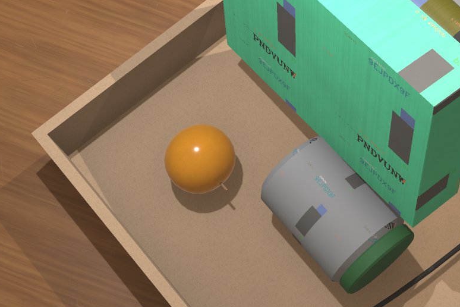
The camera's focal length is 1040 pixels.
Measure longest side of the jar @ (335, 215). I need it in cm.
14cm.

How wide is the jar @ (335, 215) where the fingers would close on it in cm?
8.3cm.

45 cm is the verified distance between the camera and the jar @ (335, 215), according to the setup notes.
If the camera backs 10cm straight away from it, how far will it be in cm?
55cm.

